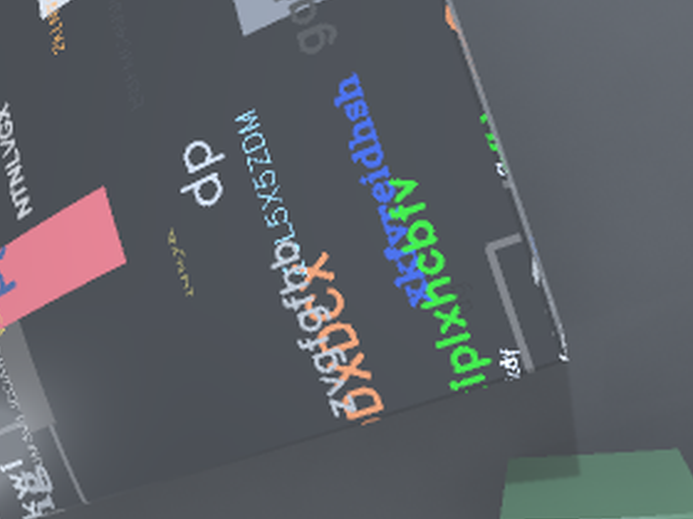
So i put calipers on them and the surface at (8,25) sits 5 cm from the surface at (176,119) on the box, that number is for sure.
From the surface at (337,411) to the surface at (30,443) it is 7.1 cm.
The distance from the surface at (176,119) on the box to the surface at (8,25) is 5 cm.
